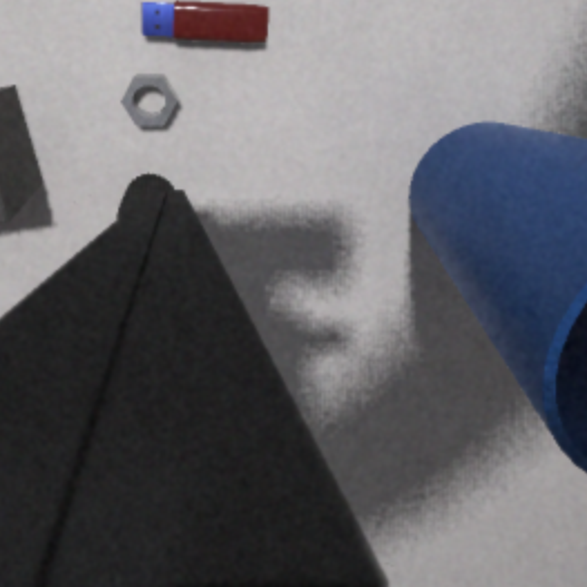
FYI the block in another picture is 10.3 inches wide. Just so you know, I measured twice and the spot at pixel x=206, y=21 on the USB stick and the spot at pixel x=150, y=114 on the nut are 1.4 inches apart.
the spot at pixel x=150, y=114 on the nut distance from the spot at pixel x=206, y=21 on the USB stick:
1.4 inches
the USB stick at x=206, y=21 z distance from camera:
5.3 inches
